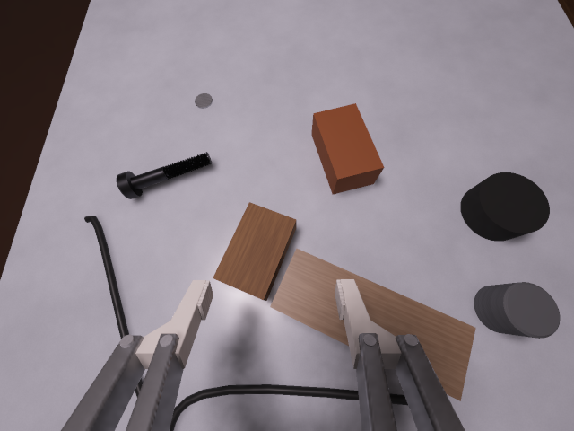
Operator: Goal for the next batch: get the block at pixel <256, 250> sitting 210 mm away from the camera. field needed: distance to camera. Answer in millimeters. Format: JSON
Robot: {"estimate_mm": 187}
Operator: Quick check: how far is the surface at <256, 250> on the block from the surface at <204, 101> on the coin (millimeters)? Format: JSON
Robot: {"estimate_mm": 172}
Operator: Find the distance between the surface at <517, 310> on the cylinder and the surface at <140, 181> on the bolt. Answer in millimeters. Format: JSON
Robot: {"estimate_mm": 287}
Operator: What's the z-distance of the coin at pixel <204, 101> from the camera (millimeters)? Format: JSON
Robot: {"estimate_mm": 261}
